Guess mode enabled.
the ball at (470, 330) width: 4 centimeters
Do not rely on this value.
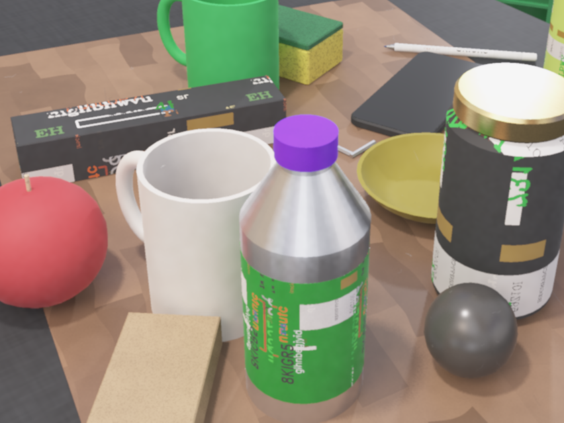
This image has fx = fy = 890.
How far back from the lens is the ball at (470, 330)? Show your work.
Physical size ≈ 5.0 cm
Opposite edges: (423, 330), (517, 330)
Size in pixels = 517 - 423 = 94 px
Depth = focal length * physical size / size in pixels = 890 * 5.0 / 94 = 47.3 cm
